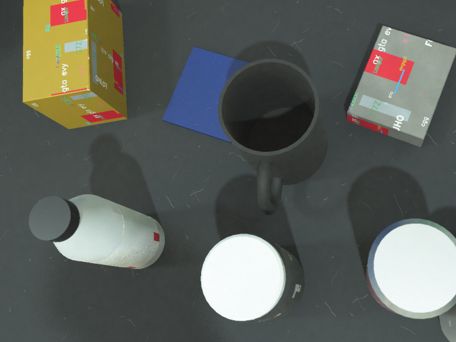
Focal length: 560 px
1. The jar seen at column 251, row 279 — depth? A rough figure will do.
38 cm
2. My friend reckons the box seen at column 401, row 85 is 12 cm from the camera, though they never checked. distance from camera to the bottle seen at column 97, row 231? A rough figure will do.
41 cm
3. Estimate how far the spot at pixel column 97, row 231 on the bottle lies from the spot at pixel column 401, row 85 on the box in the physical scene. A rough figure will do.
29 cm
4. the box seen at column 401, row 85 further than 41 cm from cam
Yes
